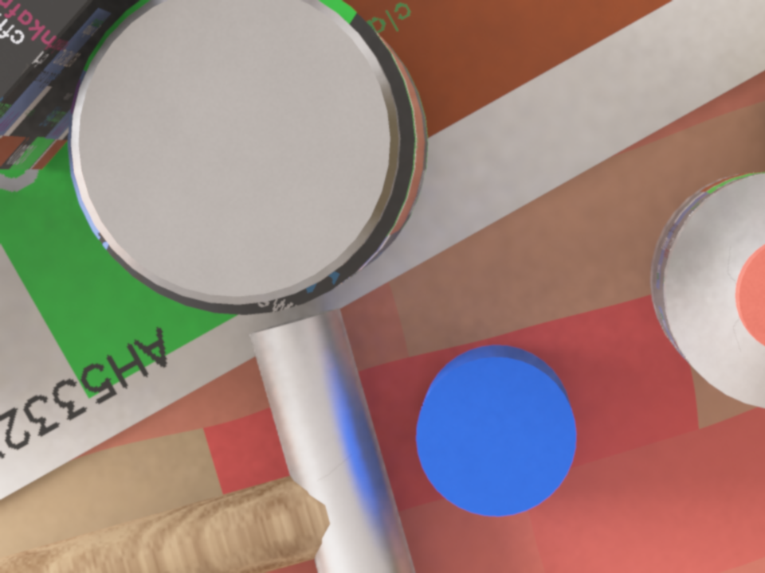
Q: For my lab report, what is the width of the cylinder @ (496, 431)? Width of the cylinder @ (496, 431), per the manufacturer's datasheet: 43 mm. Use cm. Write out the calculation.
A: Actual size ≈ 4.3 cm (given)
So the width is 4.3 cm.
